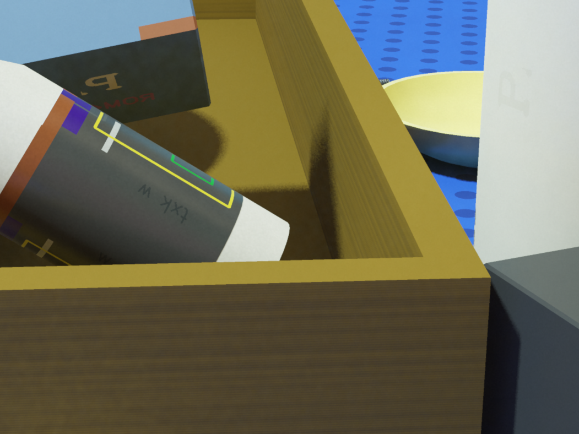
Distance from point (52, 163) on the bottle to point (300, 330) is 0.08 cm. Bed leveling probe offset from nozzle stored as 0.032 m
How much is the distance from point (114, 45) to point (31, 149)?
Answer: 0.083 m
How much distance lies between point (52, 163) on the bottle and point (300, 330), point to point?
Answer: About 0.08 m, going by the photo. Is 0.08 cm a typo?
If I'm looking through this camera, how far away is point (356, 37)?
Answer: 0.887 m
